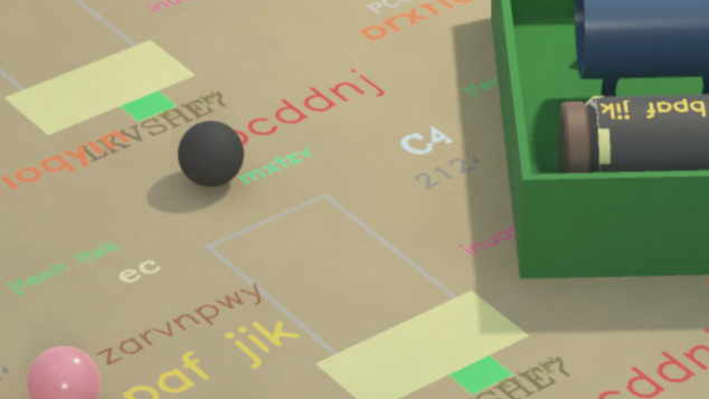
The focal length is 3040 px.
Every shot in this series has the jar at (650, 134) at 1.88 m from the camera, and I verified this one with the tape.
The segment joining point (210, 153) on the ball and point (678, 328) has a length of 0.32 m.
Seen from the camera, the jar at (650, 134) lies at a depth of 1.88 m.
